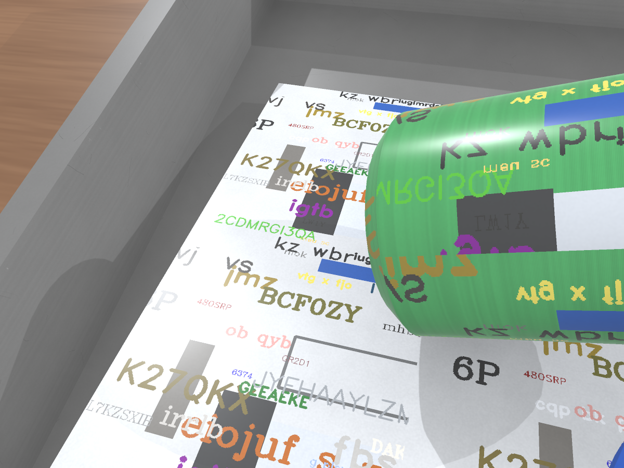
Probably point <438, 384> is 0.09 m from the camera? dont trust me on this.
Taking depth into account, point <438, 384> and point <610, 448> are 0.051 m apart.
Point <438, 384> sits 0.171 m from the camera.
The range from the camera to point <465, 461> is 0.154 m.
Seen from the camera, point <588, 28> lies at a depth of 0.308 m.
